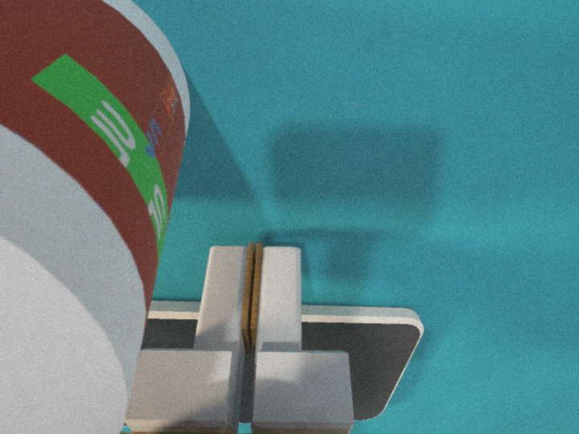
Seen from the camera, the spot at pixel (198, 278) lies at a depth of 14.8 cm.
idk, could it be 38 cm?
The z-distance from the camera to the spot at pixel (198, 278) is 14.8 cm.
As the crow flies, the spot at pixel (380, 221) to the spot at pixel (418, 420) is 14 cm.
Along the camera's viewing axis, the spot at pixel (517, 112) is 12.5 cm out.
